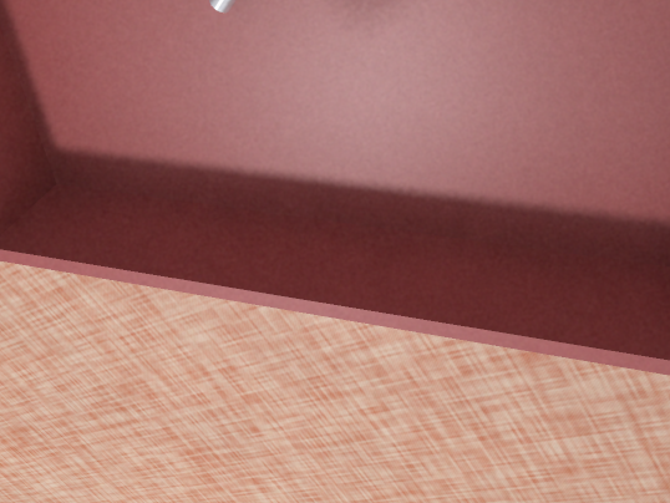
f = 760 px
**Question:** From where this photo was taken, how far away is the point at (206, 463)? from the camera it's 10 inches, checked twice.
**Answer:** Measured from the camera, the point at (206, 463) is 10 inches away.

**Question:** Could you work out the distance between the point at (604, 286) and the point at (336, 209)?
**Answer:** A straight line from the point at (604, 286) to the point at (336, 209) would be 2 inches long.

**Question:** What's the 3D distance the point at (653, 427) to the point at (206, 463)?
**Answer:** The distance from the point at (653, 427) to the point at (206, 463) is 6 inches.

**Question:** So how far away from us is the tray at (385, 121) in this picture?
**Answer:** The tray at (385, 121) is at a depth of 6 inches.

